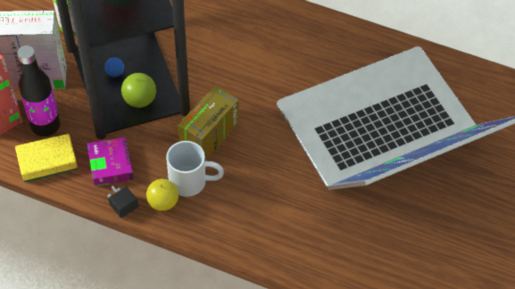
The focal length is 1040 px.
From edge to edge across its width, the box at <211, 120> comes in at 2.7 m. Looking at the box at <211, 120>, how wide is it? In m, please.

That 2.7 m doesn't fit this picture. I'd estimate 0.12 m.

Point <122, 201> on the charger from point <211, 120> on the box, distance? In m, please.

I'd say 0.23 m.

